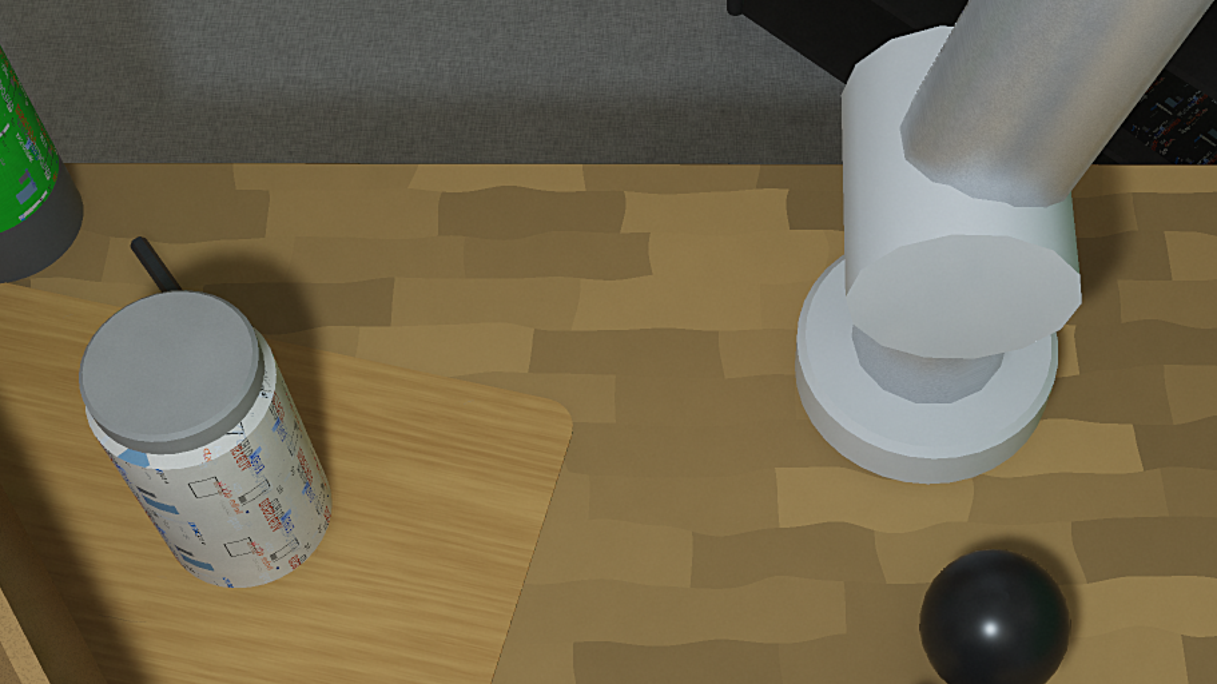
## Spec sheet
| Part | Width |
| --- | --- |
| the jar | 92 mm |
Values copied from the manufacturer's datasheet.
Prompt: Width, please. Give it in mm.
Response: 92 mm

